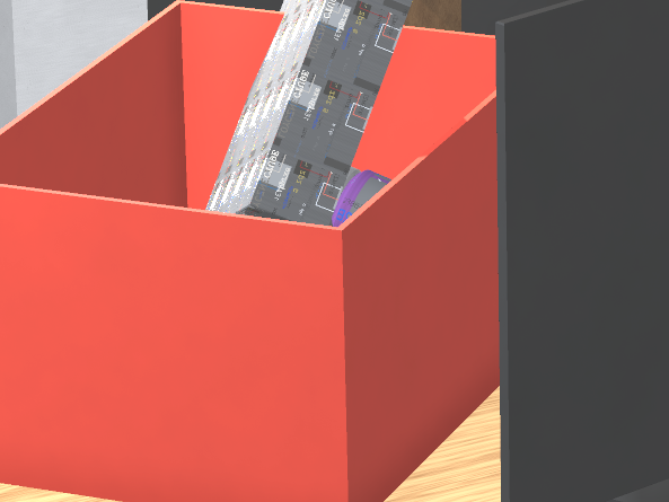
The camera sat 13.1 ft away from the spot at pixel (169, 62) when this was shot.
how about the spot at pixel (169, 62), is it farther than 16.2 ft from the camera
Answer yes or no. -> No
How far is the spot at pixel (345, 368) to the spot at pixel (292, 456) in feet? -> The 3D distance between the spot at pixel (345, 368) and the spot at pixel (292, 456) comes to 0.3 ft.
